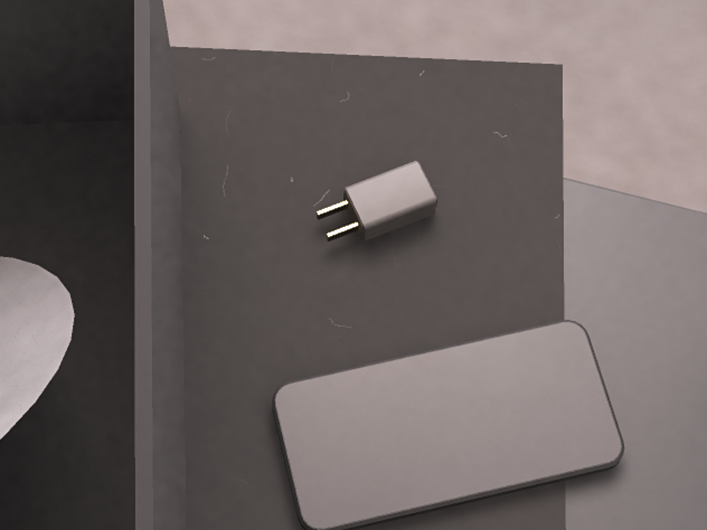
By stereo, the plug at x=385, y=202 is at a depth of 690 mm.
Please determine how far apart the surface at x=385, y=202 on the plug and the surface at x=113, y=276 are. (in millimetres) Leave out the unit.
115
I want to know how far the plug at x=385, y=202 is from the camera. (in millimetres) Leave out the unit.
690
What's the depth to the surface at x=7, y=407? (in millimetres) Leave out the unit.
552
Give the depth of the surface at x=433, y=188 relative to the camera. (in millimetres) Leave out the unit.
709
